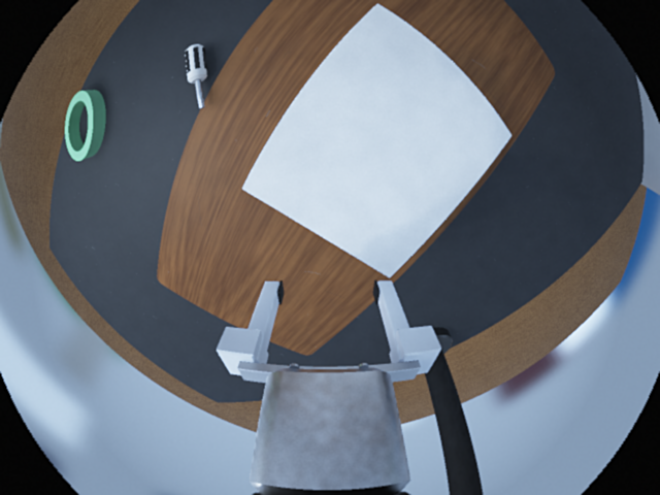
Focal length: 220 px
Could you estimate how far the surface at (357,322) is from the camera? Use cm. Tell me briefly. Around 31.4 centimeters.
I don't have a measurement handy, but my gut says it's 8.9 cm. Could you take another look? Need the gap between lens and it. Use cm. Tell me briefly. Somewhere near 31.4 centimeters.
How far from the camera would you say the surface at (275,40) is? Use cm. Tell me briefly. 13.3 centimeters or so.
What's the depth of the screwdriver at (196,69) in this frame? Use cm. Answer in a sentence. That's 12.7 centimeters.
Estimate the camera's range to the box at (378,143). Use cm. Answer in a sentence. I'd estimate 12.1 centimeters.
